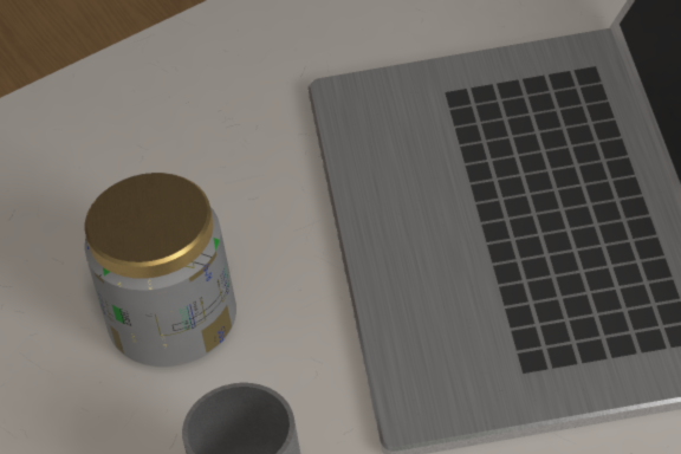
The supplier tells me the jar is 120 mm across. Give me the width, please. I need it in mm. 120 mm
